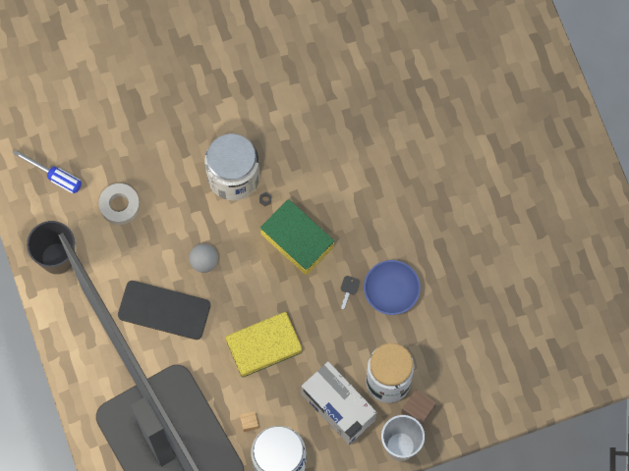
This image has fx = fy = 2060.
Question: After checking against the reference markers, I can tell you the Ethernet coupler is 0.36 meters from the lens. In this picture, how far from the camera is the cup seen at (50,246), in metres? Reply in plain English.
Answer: The depth of the cup seen at (50,246) is 3.39 meters.

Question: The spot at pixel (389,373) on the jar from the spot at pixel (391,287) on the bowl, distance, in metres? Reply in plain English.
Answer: In the real scene, the spot at pixel (389,373) on the jar and the spot at pixel (391,287) on the bowl are separated by 0.22 meters, point to point.

